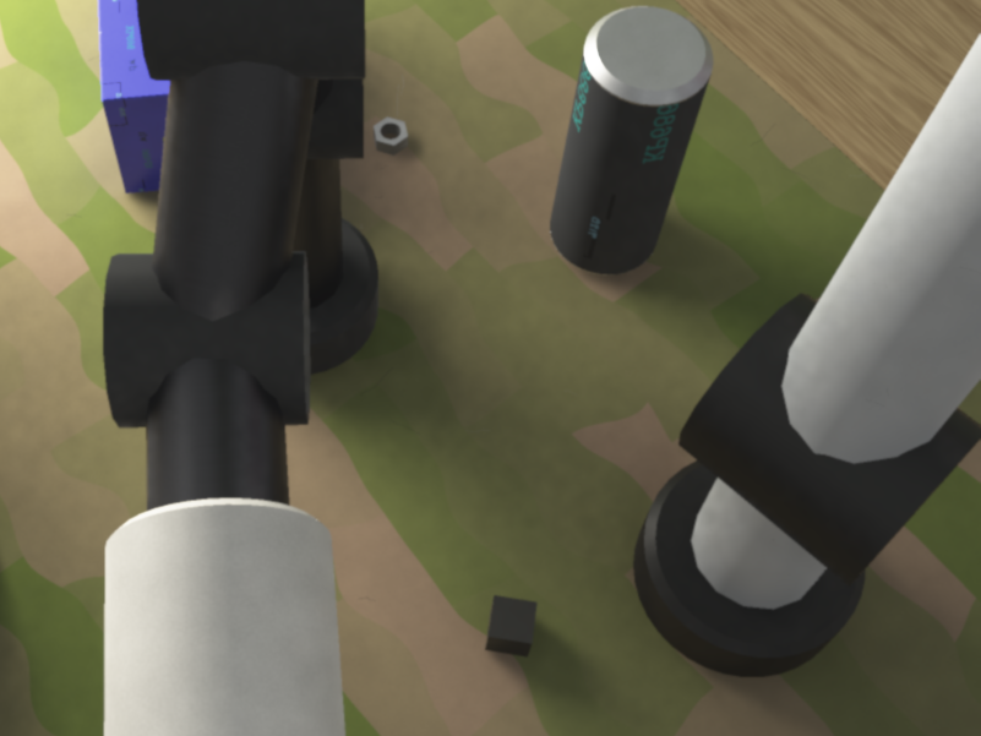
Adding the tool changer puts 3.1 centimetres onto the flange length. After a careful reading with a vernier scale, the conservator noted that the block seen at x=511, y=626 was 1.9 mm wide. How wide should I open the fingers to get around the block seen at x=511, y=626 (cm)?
About 1.9 centimetres, going by the photo. Is 1.9 mm a typo?
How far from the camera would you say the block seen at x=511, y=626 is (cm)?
Approx. 57.4 centimetres
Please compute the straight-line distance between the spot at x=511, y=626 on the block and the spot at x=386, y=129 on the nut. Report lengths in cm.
Approx. 27.4 centimetres
